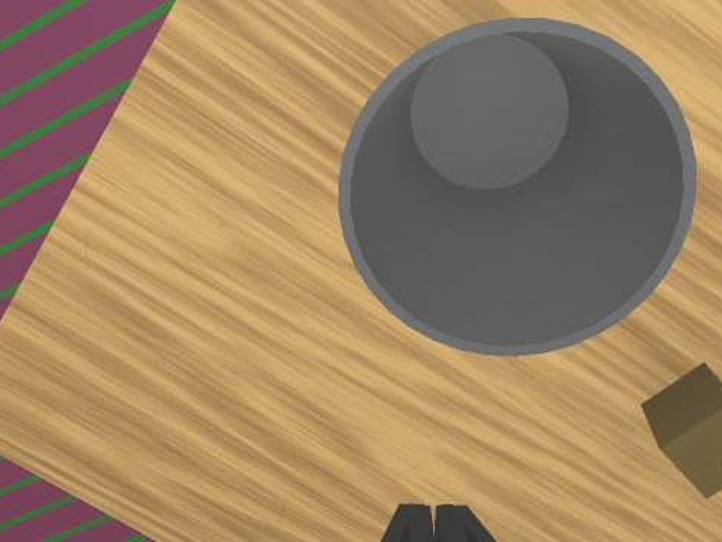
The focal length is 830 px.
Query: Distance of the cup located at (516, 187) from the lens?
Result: Close to 28.9 centimetres.
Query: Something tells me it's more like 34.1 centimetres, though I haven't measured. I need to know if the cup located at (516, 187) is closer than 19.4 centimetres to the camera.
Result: no
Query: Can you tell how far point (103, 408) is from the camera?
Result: About 34.8 centimetres.
